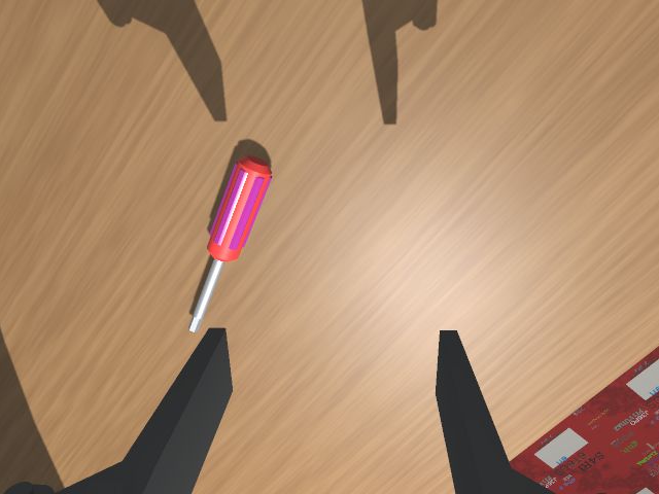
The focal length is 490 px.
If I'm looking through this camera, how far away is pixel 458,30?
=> 21.6 centimeters
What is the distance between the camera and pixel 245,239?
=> 25.3 centimeters
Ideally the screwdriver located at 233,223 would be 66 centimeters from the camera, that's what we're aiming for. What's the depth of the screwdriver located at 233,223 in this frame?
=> 24.3 centimeters
